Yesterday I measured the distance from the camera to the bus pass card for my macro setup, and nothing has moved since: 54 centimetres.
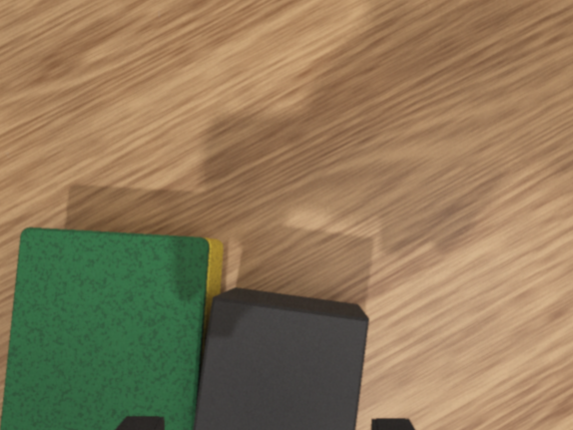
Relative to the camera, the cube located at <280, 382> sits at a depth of 18 centimetres.
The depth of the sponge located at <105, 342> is 20 centimetres.
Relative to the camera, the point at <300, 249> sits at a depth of 24 centimetres.
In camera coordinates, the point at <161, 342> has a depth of 20 centimetres.
